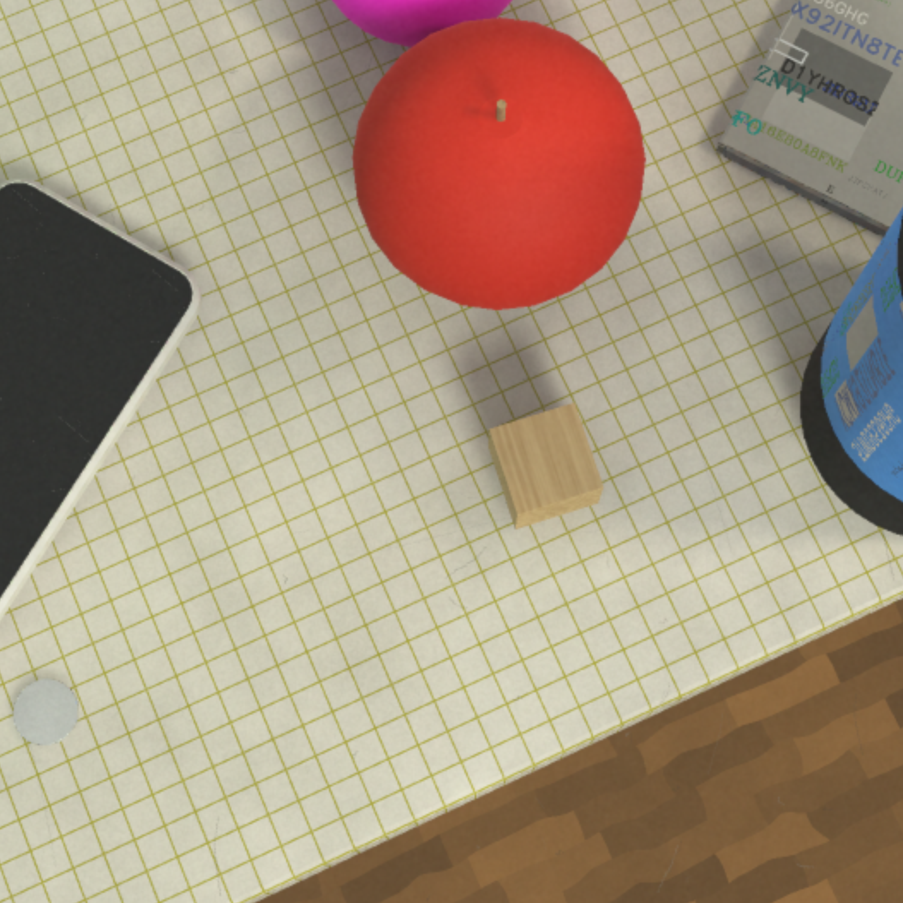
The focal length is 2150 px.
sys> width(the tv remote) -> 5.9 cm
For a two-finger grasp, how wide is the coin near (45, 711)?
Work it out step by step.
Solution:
Depth: about 60.7 cm
Edges: (14, 711), (77, 711)
Span in the image = 77 - 14 = 63 px
Real span = depth * span in the image / focal length = 60.7 * 63 / 2150 = 1.8 cm
